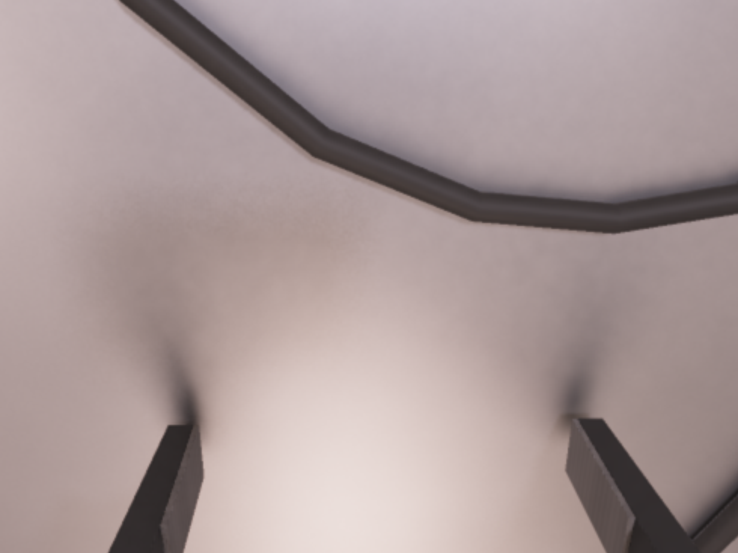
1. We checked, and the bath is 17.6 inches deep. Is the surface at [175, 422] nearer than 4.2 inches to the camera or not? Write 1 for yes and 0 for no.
0
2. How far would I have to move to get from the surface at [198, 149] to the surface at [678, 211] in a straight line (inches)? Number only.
3.4
